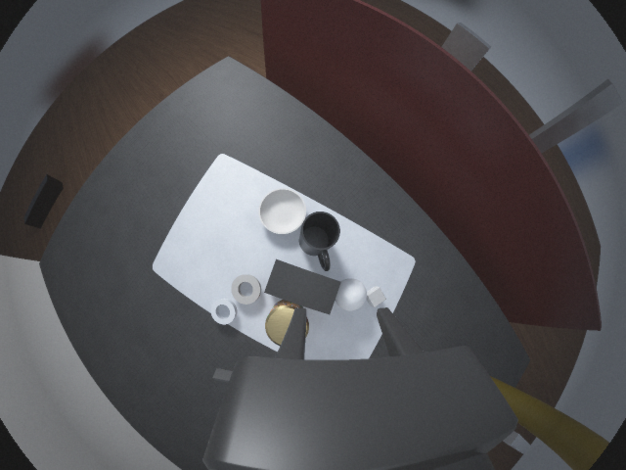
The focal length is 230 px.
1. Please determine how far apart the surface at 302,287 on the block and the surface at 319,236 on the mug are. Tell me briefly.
0.142 m or so.
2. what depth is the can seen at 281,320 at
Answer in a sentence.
It's roughly 0.349 m from the lens.
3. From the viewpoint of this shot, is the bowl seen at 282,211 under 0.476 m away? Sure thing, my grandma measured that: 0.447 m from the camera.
Yes.
